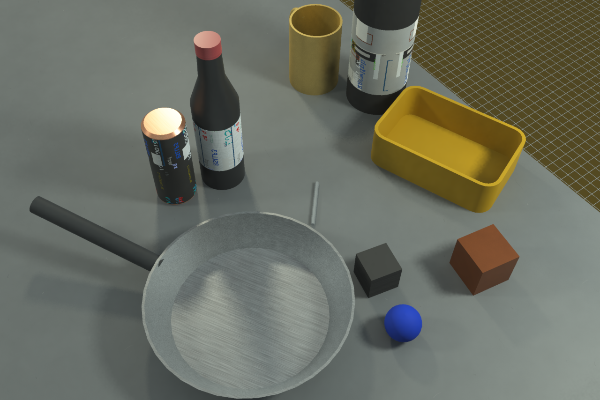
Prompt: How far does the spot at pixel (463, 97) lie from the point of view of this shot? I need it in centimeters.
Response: 213.9 centimetres

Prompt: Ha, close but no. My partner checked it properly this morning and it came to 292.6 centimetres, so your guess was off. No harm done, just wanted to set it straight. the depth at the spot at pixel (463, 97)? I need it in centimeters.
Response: 292.6 centimetres

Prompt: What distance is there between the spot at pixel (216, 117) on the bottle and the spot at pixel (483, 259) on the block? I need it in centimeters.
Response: 48.7 centimetres

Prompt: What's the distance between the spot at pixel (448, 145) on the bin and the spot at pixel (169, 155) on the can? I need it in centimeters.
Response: 54.6 centimetres

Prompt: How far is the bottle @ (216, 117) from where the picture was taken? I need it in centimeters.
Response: 111.8 centimetres

